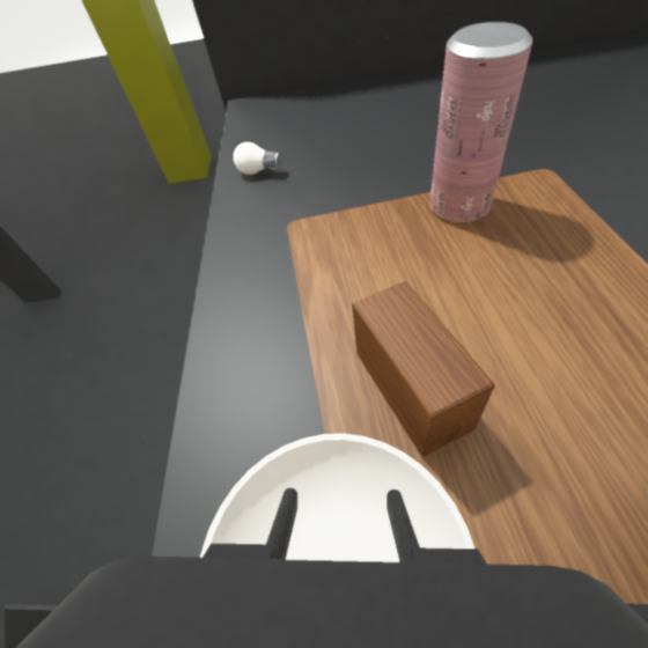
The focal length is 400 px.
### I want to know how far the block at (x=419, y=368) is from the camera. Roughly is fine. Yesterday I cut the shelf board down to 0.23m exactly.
roughly 0.2m

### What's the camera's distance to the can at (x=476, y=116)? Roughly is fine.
roughly 0.27m

